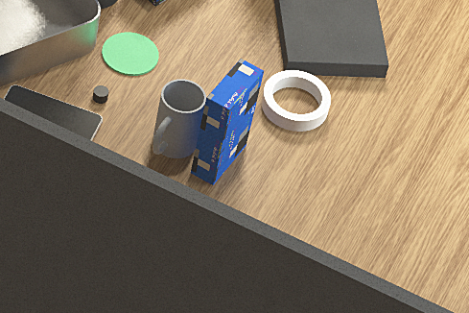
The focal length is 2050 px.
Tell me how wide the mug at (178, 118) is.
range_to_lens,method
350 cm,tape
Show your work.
Distance = 350.0 cm (from the question)
Edges: (157, 114), (200, 123)
Span in the image = √((200 - 157)² + (123 - 114)²) = 44 px
Real span = distance · span in the image / focal length = 350.0 · 44 / 2050 = 7.5 cm
